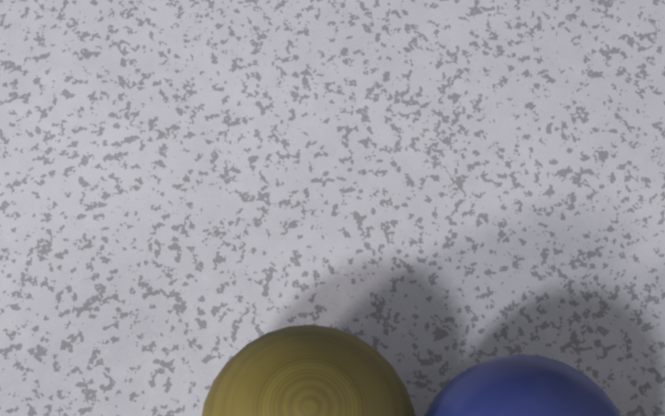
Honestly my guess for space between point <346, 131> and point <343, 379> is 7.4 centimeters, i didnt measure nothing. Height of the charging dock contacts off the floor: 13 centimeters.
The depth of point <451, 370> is 48.1 centimeters.
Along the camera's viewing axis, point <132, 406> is 47.3 centimeters out.
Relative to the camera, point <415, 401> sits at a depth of 47.7 centimeters.
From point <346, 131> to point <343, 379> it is 12.7 centimeters.
